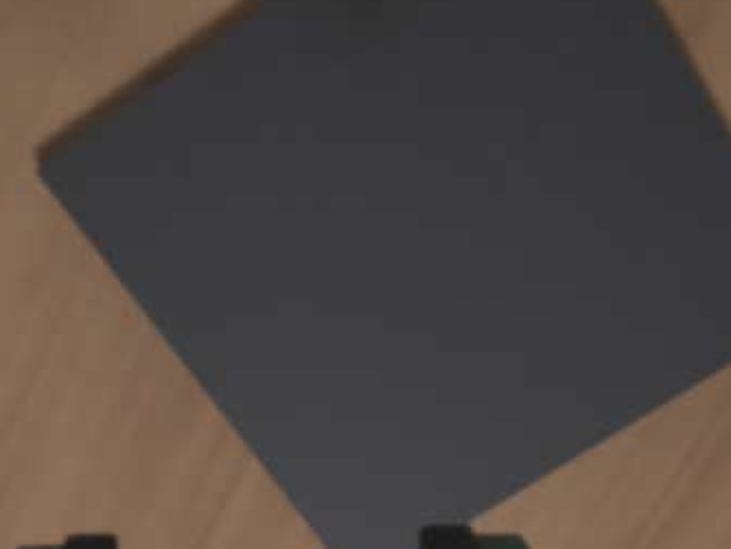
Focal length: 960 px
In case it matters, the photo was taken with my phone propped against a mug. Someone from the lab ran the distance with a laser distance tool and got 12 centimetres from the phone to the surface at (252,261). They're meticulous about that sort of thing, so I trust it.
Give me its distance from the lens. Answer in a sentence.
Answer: The depth of the surface at (252,261) is 12 centimetres.
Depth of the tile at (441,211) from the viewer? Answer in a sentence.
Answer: Relative to the camera, the tile at (441,211) sits at a depth of 12.1 centimetres.
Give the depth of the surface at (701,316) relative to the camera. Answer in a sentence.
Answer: In camera coordinates, the surface at (701,316) has a depth of 12.9 centimetres.
